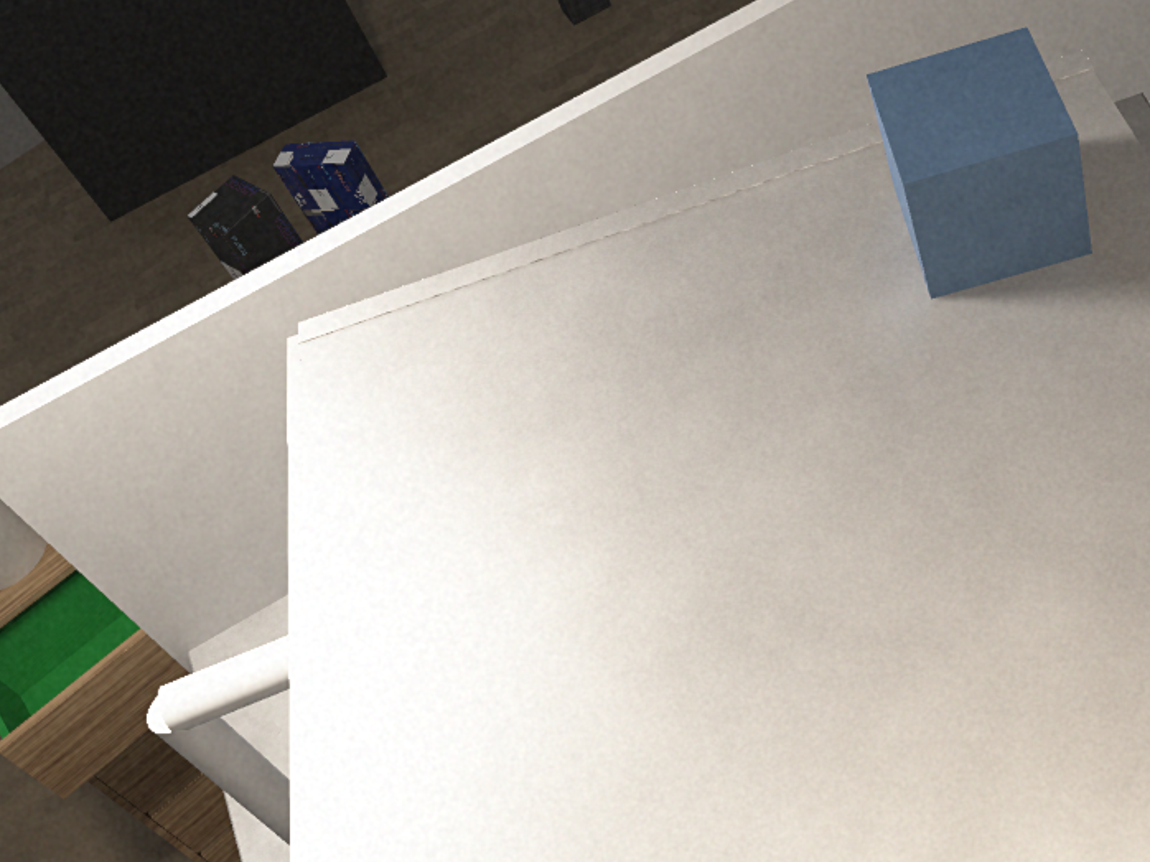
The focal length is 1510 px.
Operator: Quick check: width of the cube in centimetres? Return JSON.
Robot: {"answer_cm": 4.2}
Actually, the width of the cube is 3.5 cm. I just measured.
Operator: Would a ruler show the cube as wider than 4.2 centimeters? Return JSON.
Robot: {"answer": false}
